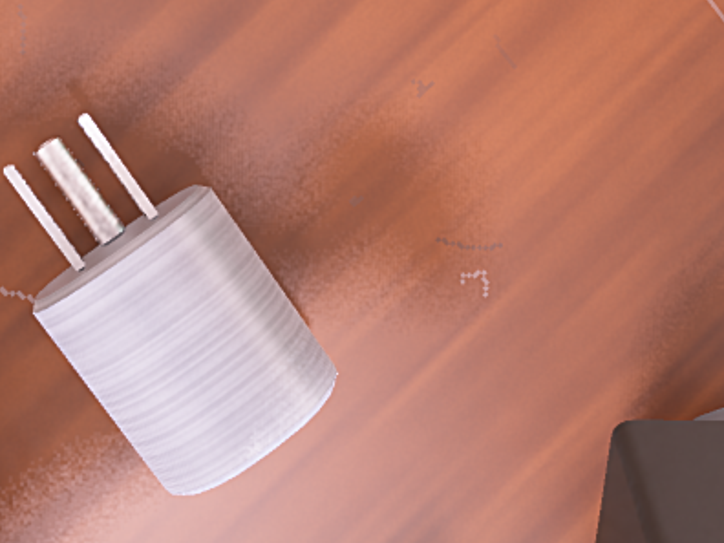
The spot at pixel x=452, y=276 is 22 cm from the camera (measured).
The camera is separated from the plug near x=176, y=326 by 17.5 cm.
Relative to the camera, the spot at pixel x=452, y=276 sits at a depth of 22 cm.
